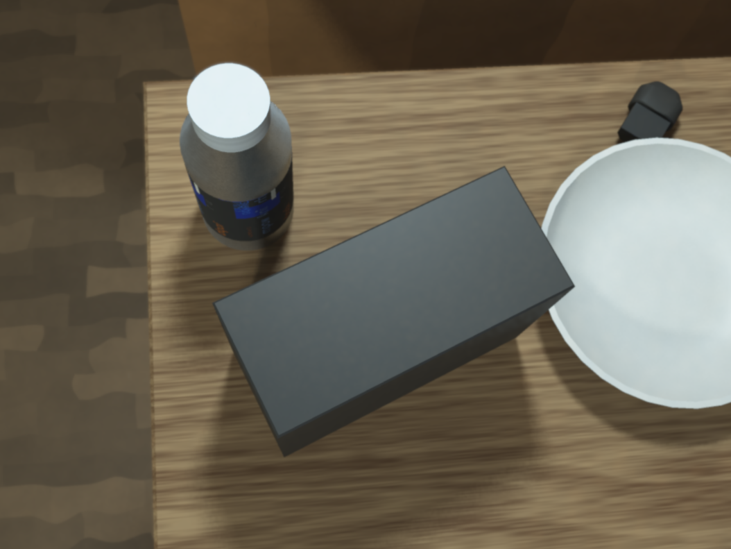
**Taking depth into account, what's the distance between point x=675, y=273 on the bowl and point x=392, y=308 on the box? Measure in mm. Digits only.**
183

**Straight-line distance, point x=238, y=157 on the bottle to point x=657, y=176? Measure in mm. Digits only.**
220

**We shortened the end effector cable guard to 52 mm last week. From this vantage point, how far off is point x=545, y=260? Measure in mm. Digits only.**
328

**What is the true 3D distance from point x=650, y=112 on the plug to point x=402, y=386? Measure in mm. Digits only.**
203

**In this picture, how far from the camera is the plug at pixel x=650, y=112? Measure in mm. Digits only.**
443

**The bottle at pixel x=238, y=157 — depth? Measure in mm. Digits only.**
333

